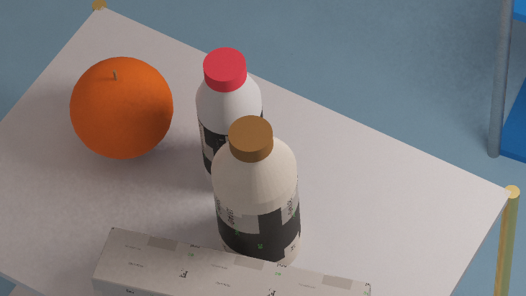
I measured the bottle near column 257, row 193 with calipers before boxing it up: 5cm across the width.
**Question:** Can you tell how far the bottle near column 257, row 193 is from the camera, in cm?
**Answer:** 102.5cm

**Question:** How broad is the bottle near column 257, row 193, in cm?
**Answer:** 5cm

